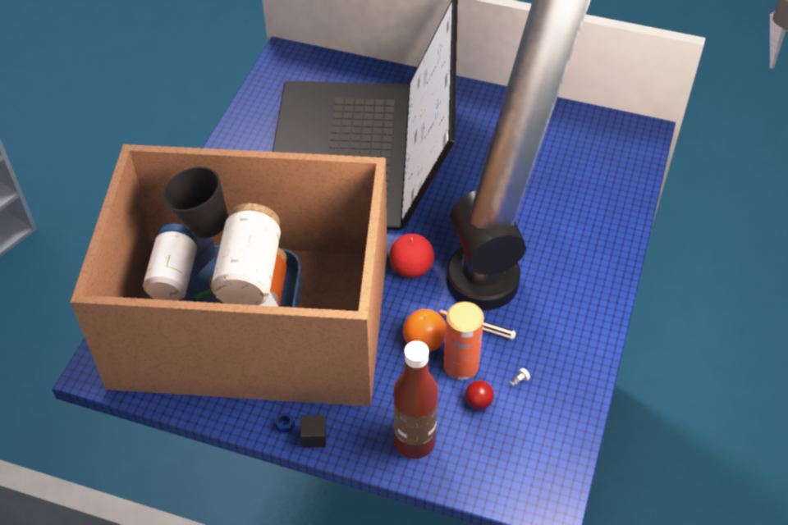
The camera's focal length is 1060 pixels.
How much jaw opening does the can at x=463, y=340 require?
5 centimetres
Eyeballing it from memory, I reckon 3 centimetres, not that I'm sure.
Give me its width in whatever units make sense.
5 centimetres
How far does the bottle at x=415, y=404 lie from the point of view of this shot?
140 centimetres
